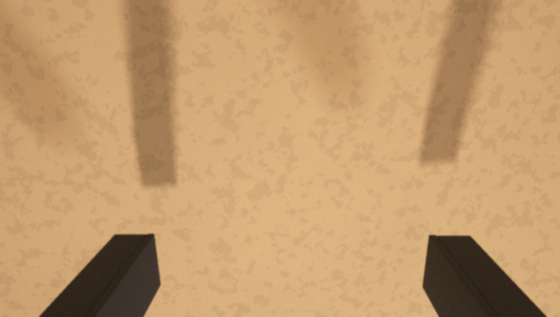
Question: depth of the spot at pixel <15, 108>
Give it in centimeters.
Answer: around 9.5 cm

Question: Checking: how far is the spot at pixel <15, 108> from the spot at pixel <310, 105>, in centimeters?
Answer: around 7.8 cm

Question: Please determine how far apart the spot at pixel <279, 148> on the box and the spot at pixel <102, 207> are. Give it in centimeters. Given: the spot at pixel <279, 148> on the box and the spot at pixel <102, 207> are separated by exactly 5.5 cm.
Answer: 5.5 cm

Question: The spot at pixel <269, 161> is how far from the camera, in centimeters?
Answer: around 10.3 cm

